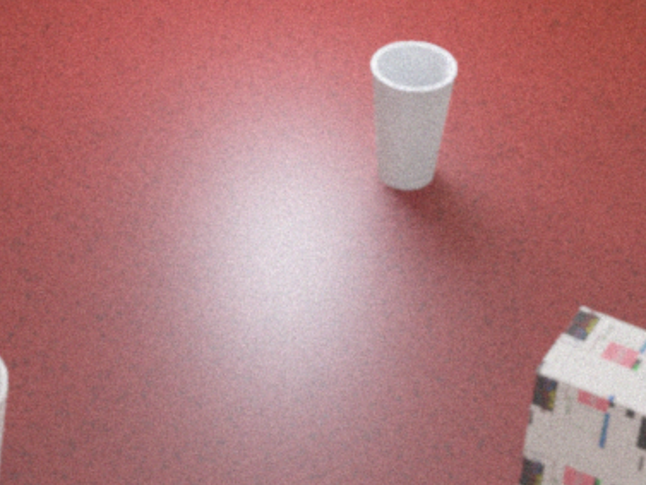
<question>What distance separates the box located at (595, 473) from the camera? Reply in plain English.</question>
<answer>The box located at (595, 473) is at a depth of 1.147 metres.</answer>
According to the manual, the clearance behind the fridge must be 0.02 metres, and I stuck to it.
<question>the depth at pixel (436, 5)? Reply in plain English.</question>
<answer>The camera is separated from pixel (436, 5) by 1.816 metres.</answer>
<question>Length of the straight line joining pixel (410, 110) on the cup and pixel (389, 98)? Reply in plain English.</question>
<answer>As the crow flies, pixel (410, 110) on the cup to pixel (389, 98) is 0.019 metres.</answer>
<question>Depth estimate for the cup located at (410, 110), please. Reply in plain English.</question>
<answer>The camera sees the cup located at (410, 110) at a depth of 1.534 metres.</answer>
